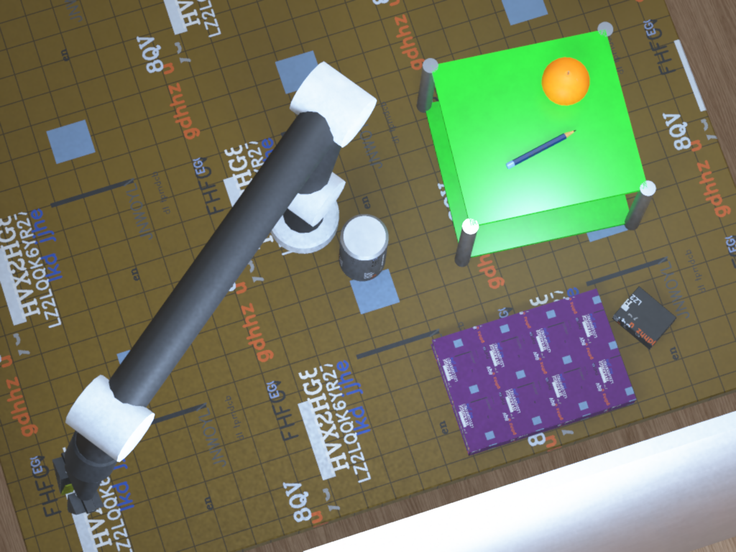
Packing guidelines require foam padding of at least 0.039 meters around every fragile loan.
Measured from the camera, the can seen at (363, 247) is 3.58 meters away.
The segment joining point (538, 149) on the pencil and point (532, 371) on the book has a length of 0.32 meters.
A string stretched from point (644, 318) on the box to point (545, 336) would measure 0.14 meters.
